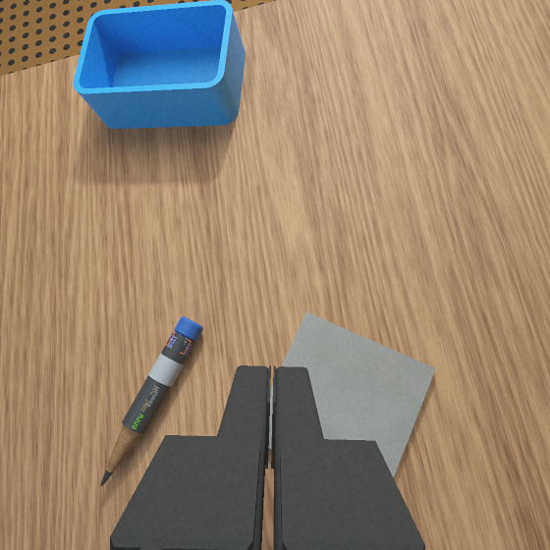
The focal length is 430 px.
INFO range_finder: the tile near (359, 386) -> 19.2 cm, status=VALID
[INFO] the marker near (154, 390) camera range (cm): 19.9
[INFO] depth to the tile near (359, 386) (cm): 19.2
